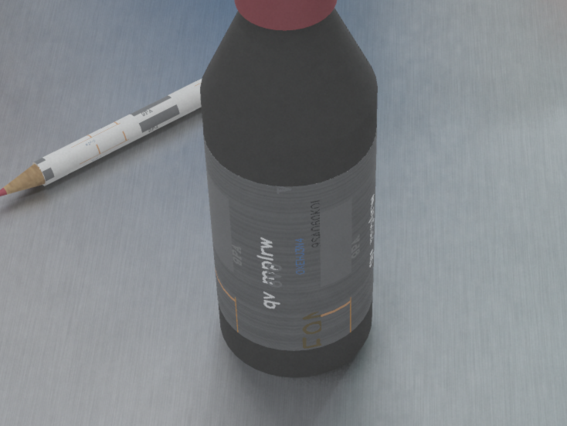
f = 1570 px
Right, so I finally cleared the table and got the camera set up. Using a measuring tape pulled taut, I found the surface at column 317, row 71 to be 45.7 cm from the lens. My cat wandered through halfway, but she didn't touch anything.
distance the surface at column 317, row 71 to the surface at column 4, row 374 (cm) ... 17.1
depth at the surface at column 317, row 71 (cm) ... 45.7
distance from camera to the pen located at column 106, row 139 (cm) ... 61.5
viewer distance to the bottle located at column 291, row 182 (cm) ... 47.4
